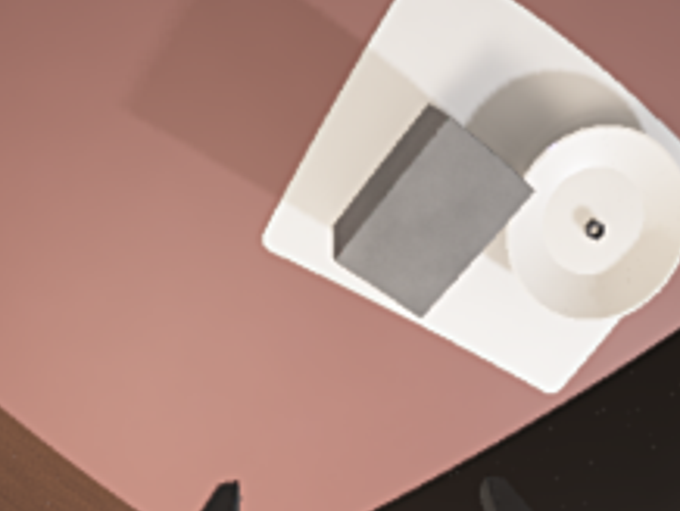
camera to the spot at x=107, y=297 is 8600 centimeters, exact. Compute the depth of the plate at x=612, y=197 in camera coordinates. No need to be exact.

roughly 43 centimeters

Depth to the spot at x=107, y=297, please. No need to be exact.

Roughly 46 centimeters. The 8600 centimeters figure must have the wrong number or unit.

